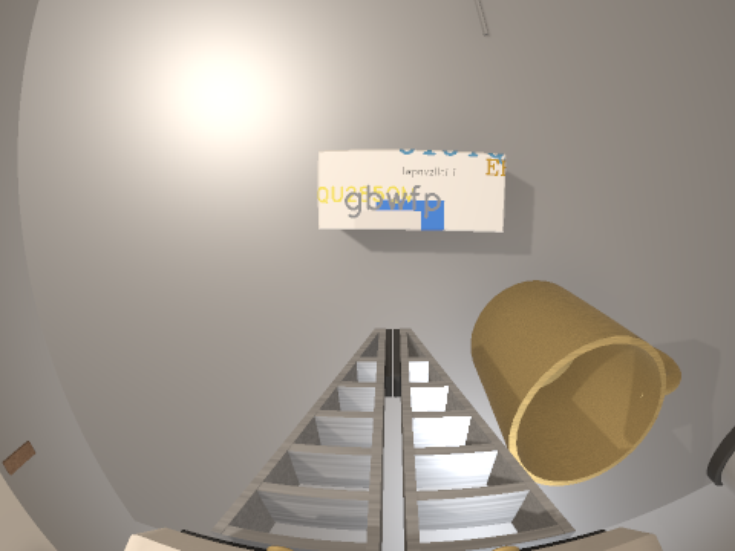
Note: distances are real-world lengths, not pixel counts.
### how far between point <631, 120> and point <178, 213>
about 291 mm

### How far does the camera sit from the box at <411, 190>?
about 151 mm

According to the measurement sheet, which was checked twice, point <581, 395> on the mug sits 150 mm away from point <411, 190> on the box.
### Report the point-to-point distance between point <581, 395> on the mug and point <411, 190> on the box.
150 mm

